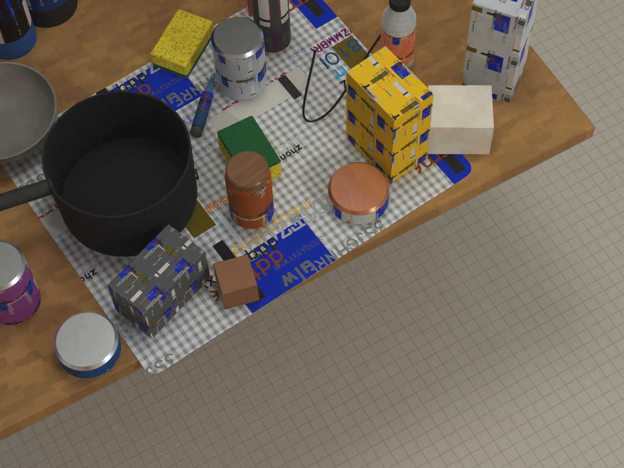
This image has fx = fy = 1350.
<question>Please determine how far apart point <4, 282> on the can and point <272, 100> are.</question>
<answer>0.49 meters</answer>
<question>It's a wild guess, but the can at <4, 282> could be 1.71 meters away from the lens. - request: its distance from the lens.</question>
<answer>1.72 meters</answer>
